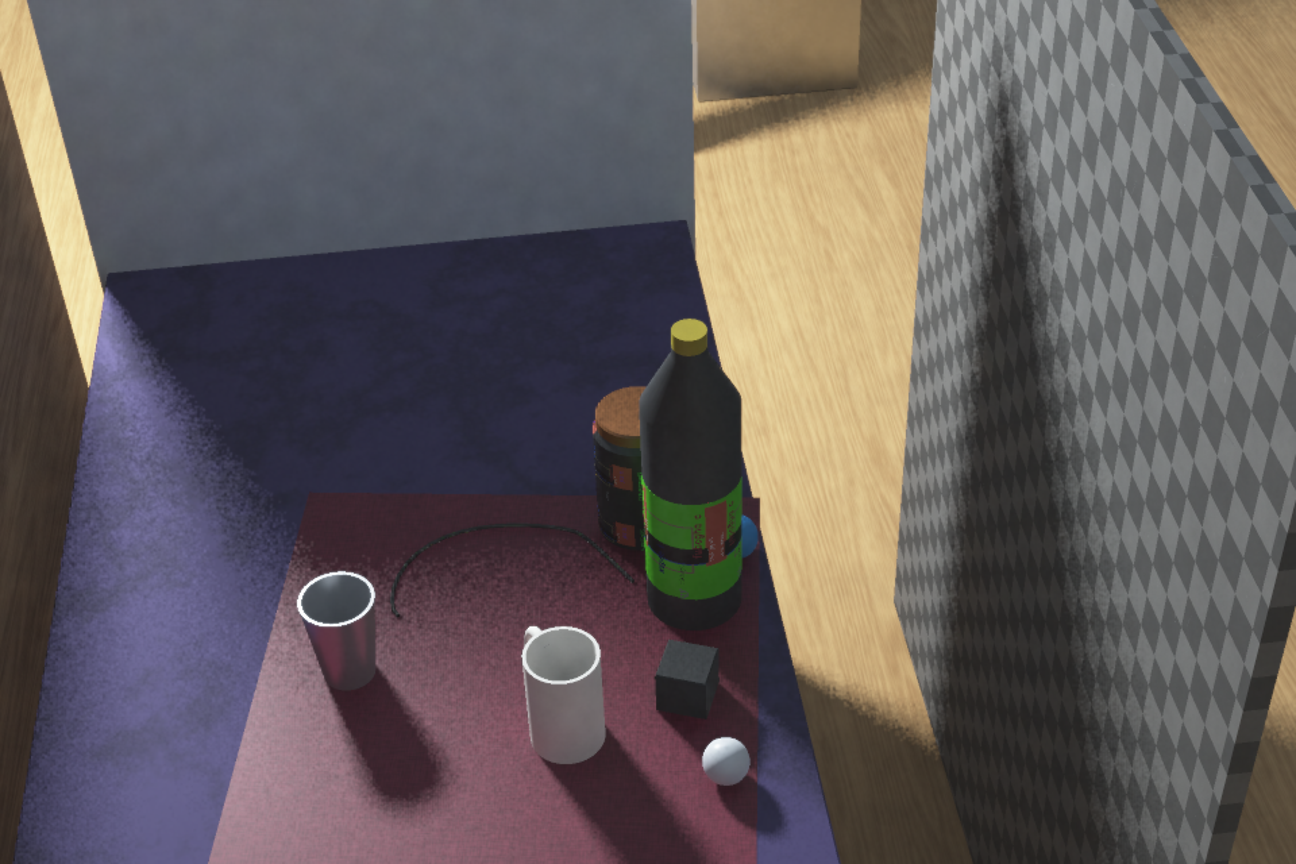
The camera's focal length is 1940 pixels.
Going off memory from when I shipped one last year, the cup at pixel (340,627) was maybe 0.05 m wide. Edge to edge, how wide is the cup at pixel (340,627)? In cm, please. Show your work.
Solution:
Depth ~ 168.1 cm
Edges: (307, 631), (374, 631)
Apparent size = 374 - 307 = 67 px
Real size = depth * apparent size / focal length = 168.1 * 67 / 1940 = 5.8 cm
